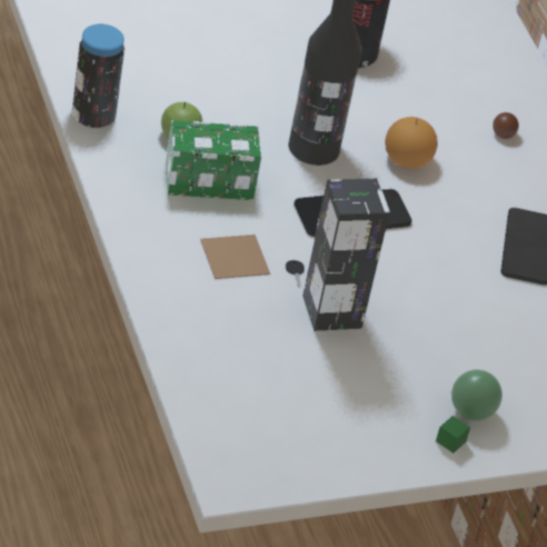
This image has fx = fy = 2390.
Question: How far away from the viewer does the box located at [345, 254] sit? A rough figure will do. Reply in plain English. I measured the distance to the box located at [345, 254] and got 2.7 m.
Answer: It's 2.7 m.

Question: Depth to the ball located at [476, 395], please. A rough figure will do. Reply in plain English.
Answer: 2.7 m.

